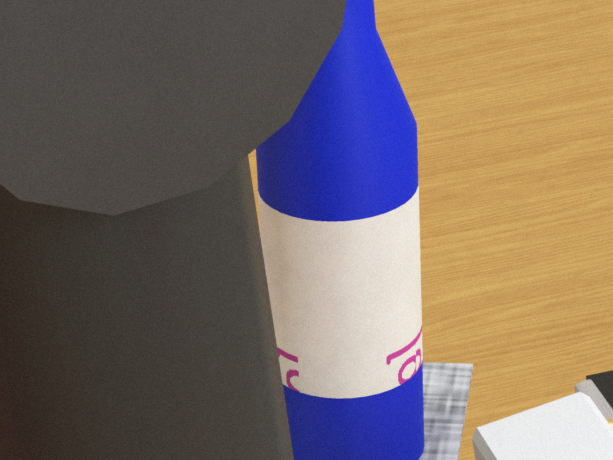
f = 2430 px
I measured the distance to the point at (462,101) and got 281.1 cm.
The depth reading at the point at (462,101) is 281.1 cm.
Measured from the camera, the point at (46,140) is 43 cm away.
